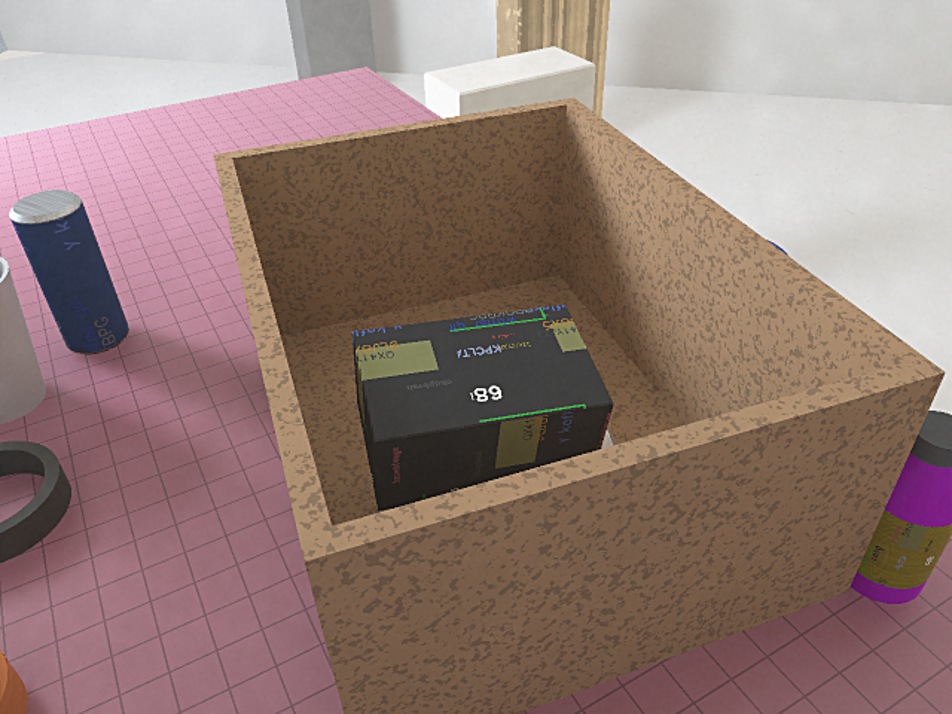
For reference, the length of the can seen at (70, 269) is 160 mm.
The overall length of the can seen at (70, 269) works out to 160 mm.
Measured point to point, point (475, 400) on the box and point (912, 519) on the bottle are 279 mm apart.
